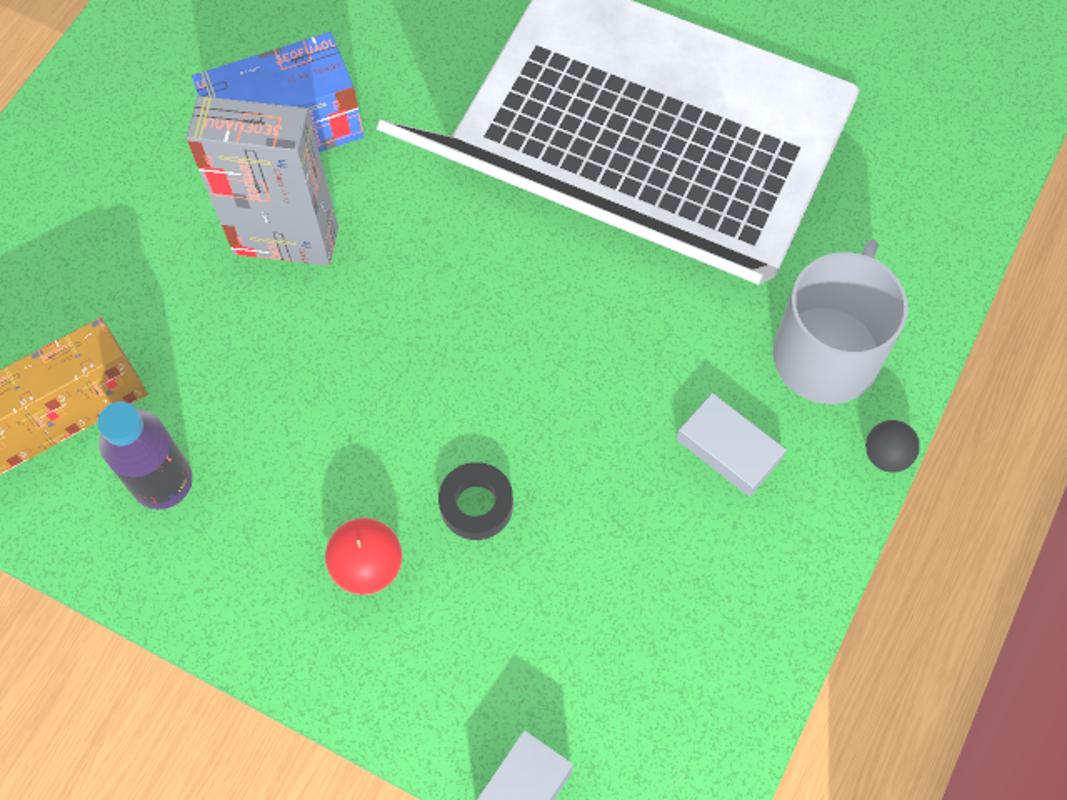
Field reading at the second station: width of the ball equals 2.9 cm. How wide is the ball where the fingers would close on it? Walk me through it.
Physical size = 2.9 cm, as given
There's nothing to calculate: the width is 2.9 cm.
